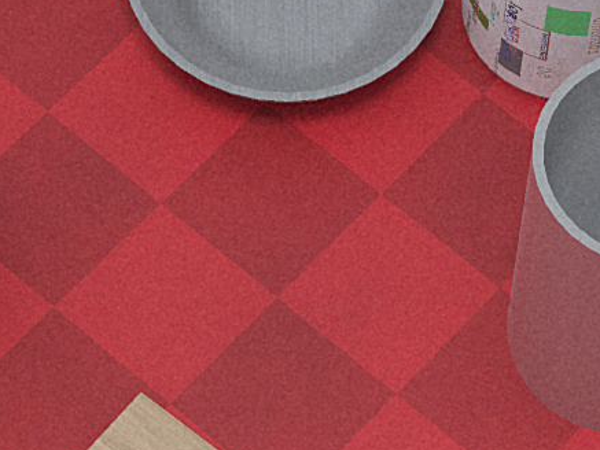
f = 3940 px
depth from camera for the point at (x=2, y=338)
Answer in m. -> 1.176 metres
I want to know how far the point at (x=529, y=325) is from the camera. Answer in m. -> 1.142 metres
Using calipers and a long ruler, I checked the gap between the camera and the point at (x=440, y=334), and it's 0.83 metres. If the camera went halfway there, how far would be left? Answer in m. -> 0.415 metres
